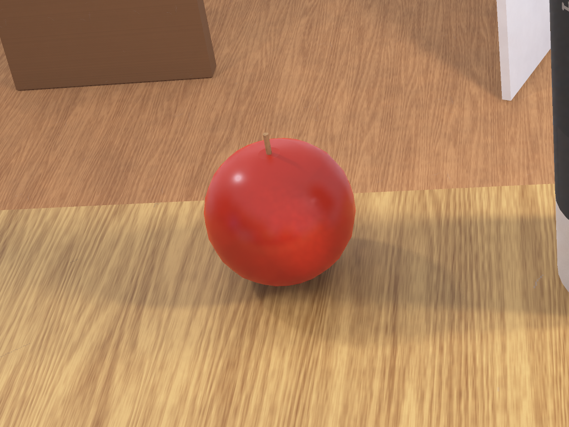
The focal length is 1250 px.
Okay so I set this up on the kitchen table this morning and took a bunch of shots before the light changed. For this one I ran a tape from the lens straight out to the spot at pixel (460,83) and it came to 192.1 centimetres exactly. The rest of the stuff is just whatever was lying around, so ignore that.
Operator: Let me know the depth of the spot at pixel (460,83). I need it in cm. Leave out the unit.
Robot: 192.1
